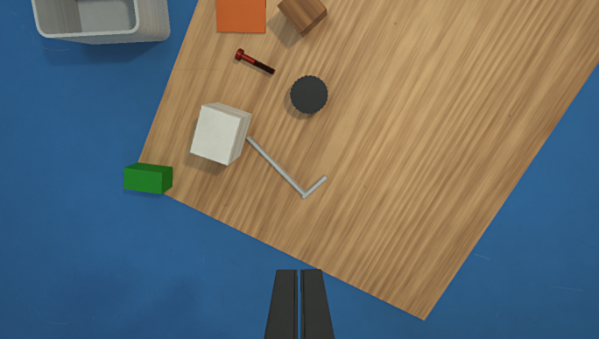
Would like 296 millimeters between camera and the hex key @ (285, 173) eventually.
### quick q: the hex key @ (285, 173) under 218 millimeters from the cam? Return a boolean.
False

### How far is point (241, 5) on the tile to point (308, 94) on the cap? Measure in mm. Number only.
103

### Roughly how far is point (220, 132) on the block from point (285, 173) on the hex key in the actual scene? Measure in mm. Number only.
80

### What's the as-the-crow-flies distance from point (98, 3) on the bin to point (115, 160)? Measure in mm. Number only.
157

